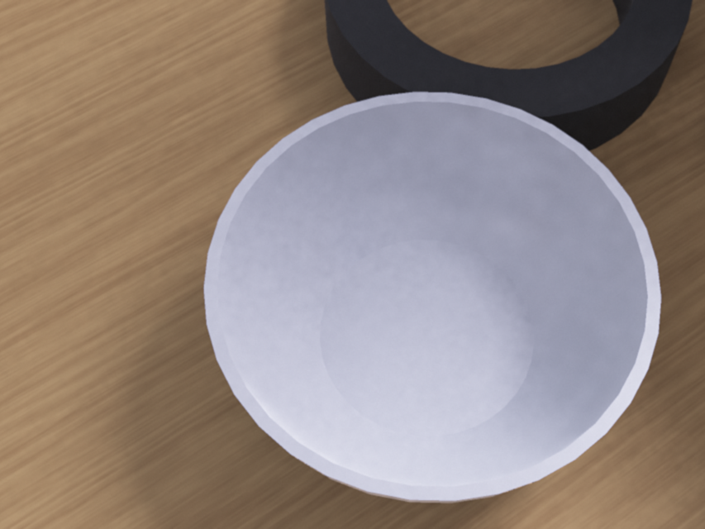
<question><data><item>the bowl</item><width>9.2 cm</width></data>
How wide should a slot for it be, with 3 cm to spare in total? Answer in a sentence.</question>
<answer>That would be 12.2 cm.</answer>
